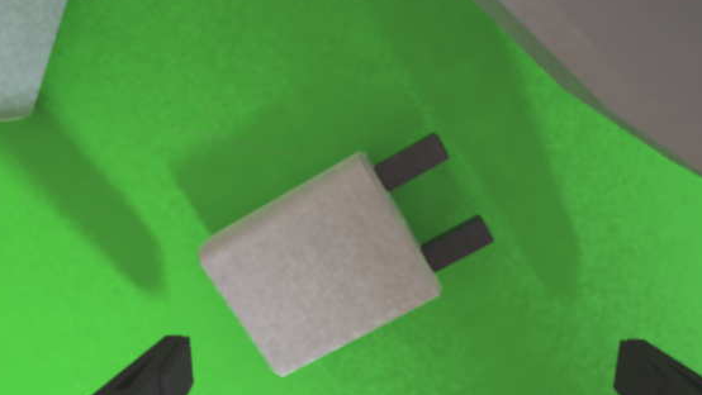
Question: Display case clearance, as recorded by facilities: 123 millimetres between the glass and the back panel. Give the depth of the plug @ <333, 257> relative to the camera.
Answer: 109 millimetres

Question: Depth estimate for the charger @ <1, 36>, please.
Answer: 93 millimetres

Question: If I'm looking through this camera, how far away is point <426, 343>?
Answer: 130 millimetres

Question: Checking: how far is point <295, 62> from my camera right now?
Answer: 114 millimetres

